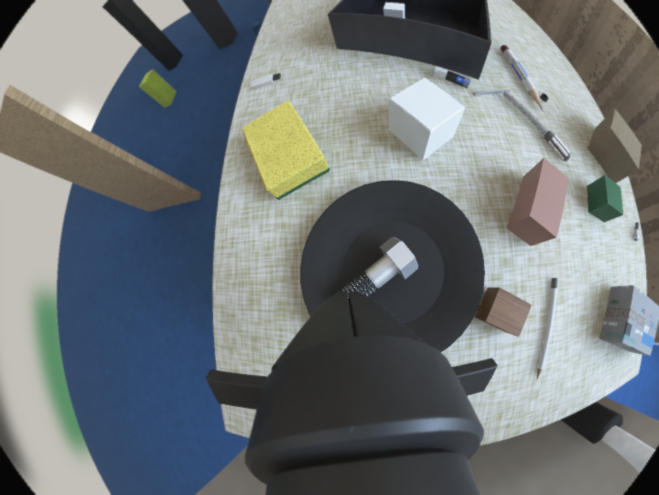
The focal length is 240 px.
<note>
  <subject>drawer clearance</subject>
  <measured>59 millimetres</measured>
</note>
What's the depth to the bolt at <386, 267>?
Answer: 192 millimetres
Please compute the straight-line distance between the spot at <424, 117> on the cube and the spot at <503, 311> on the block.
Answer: 187 millimetres
